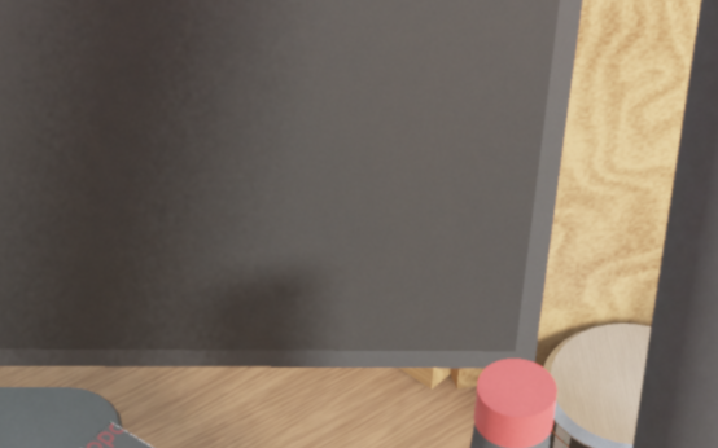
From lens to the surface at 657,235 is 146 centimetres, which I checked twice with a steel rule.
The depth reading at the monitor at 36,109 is 123 centimetres.
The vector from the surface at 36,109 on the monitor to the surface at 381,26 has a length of 14 centimetres.
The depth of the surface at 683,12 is 137 centimetres.
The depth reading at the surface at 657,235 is 146 centimetres.
